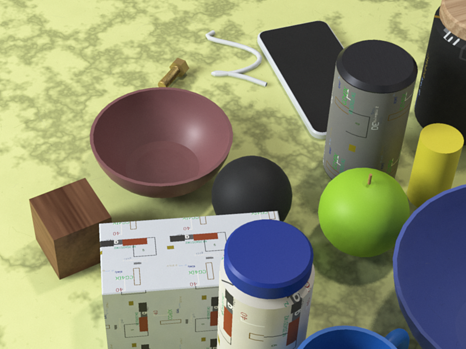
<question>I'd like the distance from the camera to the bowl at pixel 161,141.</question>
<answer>35.5 in from the camera.</answer>
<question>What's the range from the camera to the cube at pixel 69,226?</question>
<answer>30.3 in from the camera.</answer>
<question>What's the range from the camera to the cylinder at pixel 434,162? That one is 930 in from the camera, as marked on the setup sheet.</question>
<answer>I think there's been a mix-up: it looks like 32 in, not 930 in.</answer>
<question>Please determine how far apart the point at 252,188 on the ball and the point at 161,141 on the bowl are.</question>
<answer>The distance is about 5.8 in.</answer>
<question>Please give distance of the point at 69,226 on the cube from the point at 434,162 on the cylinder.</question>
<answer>Roughly 11.8 in.</answer>
